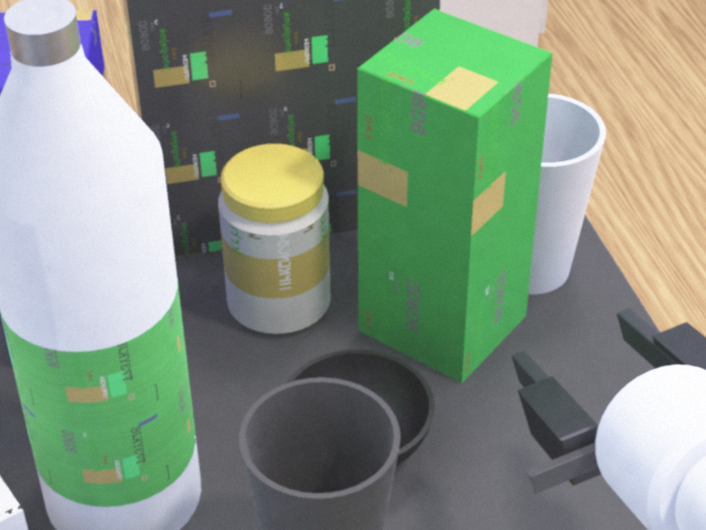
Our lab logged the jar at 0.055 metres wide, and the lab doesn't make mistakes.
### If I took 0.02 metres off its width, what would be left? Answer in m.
0.035 metres

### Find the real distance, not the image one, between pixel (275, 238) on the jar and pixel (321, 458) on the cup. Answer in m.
0.132 metres

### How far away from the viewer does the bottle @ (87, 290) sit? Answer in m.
0.579 metres

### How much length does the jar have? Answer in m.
0.1 metres

